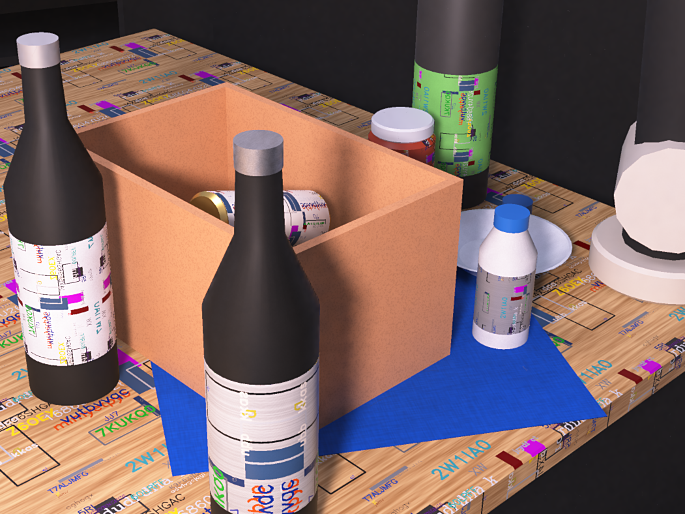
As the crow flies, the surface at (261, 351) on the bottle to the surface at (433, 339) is 31.7 centimetres.
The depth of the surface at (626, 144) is 115.3 centimetres.
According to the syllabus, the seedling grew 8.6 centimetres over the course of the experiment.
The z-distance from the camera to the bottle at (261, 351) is 73 centimetres.
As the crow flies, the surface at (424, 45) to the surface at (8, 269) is 48 centimetres.
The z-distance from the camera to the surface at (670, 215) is 109.4 centimetres.
